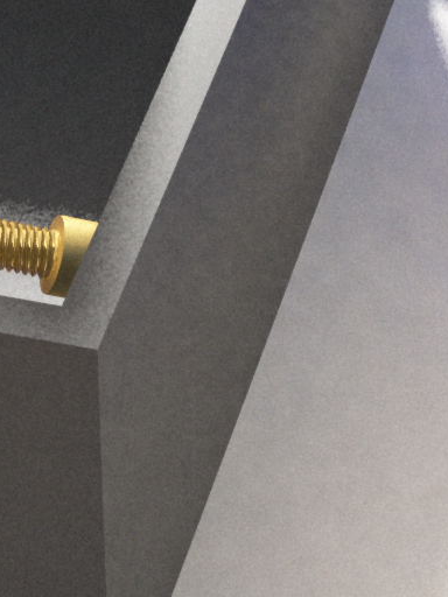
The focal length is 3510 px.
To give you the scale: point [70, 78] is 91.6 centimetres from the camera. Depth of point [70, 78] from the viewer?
91.6 centimetres
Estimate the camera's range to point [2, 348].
Around 67.5 centimetres
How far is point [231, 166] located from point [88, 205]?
Around 11.8 centimetres
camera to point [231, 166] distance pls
Around 76.6 centimetres
